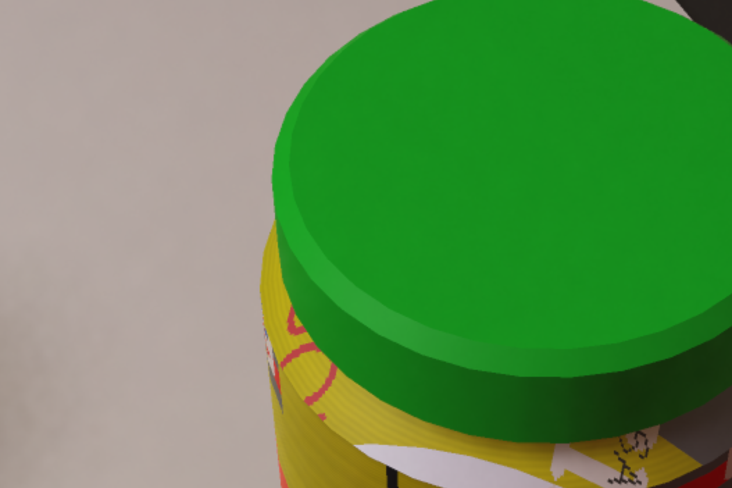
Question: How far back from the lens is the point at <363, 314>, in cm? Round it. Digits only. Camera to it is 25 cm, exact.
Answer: 25

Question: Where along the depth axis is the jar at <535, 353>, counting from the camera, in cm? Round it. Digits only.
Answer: 24

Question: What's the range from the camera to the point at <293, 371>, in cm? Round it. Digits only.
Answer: 27

